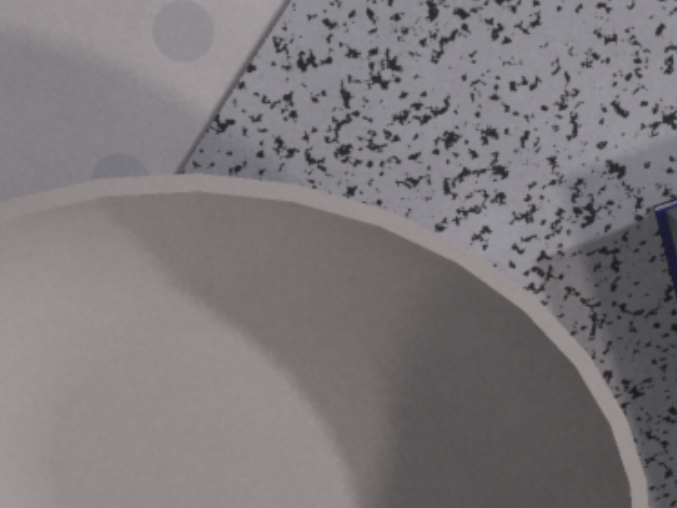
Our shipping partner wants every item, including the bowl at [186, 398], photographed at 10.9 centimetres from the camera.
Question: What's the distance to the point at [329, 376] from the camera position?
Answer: The camera is 20.5 centimetres from the point at [329, 376].

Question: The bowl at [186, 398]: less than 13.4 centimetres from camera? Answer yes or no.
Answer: no

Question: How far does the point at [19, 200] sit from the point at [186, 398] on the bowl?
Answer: Close to 7.7 centimetres.

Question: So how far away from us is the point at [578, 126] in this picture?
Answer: Close to 18.9 centimetres.

